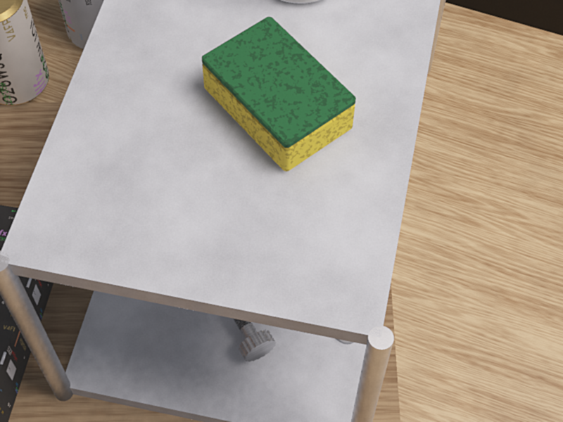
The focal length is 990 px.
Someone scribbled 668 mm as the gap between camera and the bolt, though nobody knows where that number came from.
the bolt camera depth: 785 mm
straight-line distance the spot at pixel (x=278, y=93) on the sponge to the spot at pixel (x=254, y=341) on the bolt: 234 mm
